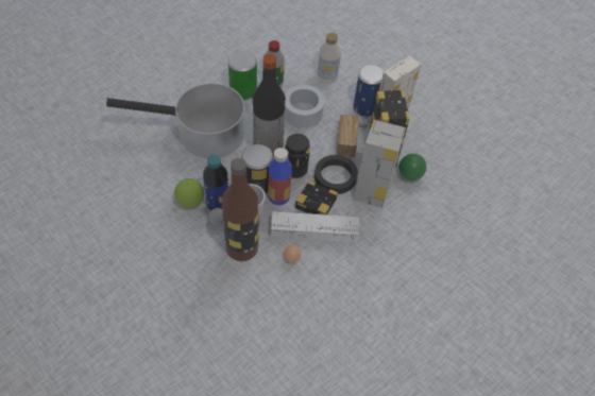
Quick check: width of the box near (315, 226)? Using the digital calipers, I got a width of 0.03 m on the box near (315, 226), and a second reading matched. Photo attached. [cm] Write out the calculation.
True size = 3.0 cm, as given
So the width is 3.0 cm.
